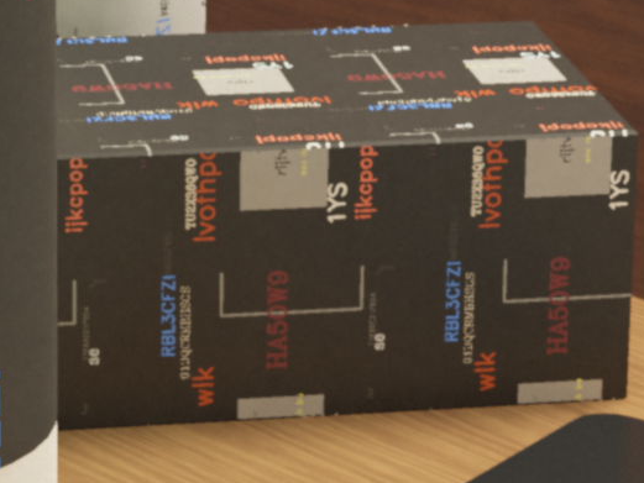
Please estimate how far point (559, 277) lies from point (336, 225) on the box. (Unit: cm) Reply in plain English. Close to 5.3 cm.
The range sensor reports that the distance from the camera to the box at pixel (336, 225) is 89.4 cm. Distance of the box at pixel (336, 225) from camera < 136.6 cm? yes
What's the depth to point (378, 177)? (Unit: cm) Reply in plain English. The camera is 89.2 cm from point (378, 177).
